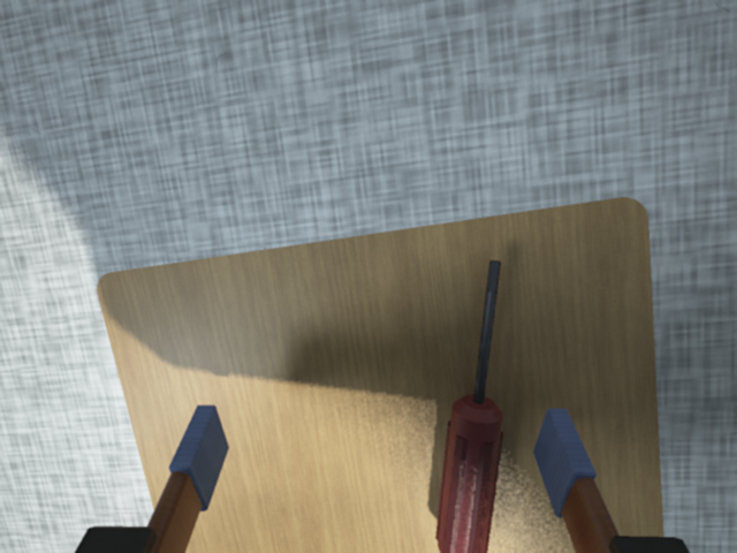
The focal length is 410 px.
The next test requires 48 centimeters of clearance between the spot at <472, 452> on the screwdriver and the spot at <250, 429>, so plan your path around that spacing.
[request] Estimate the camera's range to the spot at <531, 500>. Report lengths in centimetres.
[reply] Maybe 15.5 centimeters.
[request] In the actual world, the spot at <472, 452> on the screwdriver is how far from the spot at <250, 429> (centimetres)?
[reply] Roughly 8.8 centimeters in a straight line.
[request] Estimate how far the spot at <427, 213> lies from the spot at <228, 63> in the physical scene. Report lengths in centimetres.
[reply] Just about 8.6 centimeters.
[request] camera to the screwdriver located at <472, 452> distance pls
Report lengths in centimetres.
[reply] Maybe 13.6 centimeters.
